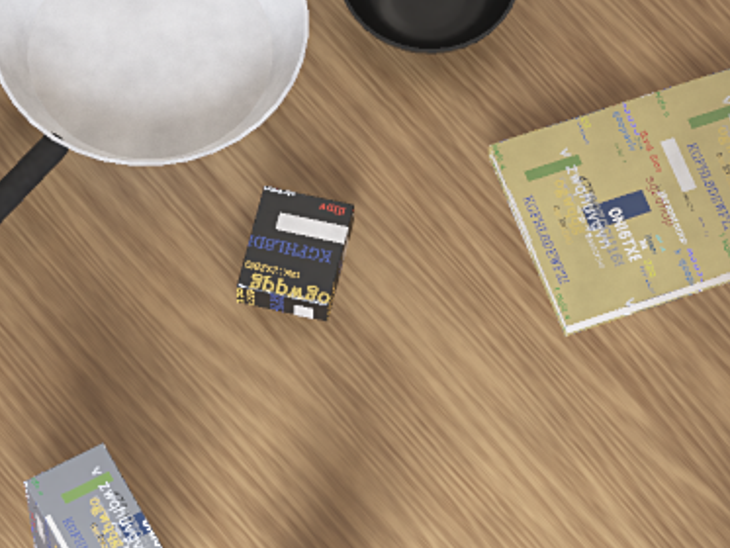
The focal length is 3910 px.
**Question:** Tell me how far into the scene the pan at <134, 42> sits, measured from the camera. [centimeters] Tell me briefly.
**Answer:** 297 cm from the camera.

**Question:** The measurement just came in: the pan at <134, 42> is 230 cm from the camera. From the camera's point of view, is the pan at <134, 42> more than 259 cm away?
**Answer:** No

